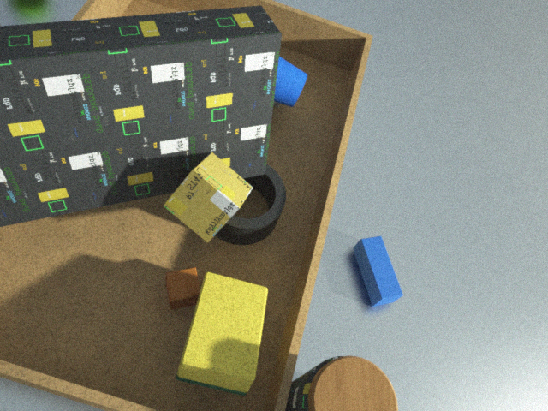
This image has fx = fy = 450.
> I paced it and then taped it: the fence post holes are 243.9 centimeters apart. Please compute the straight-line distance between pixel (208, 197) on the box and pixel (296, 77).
~23.6 centimeters
